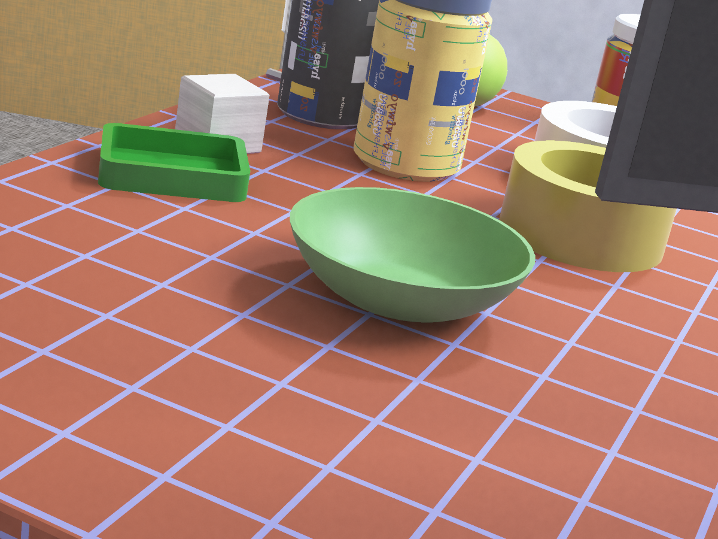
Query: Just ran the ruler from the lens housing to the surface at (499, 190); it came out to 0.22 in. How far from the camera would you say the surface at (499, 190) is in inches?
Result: About 36 in, going by the photo. Is 0.22 in a typo?
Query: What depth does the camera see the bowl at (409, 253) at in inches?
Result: 29.7 in
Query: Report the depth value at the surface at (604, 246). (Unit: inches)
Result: 31.4 in
